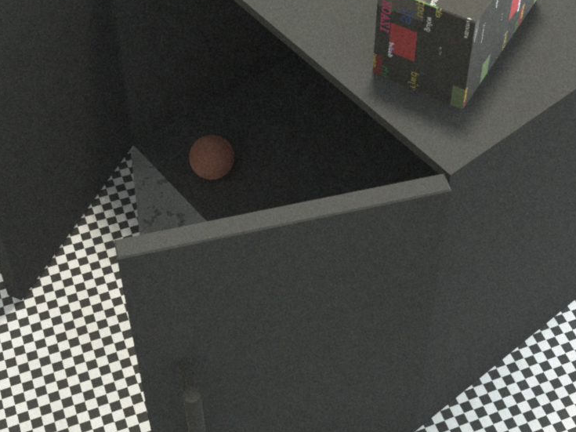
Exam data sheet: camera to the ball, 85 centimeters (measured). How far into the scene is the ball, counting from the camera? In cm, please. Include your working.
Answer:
Distance: about 85.0 cm, as given
No estimate is needed, so the answer is 85.0 cm.
